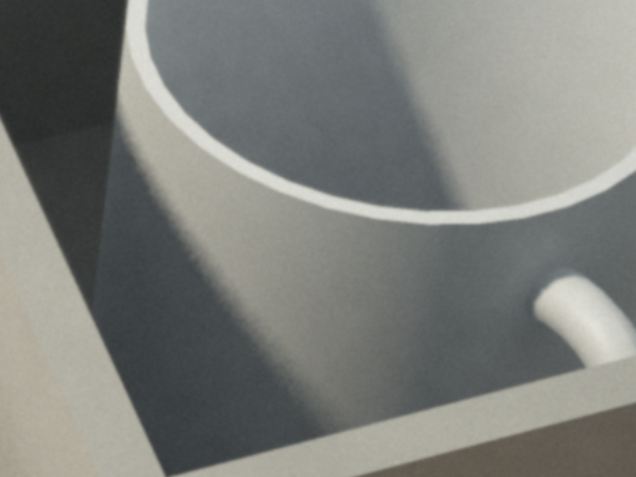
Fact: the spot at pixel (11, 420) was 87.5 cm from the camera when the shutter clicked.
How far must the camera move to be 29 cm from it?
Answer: 58.5 cm.
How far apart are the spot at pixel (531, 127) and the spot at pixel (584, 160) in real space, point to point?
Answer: 1.3 cm.
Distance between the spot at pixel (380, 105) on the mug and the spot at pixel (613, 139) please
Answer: 4.8 cm.
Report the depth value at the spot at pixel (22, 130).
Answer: 117.6 cm.
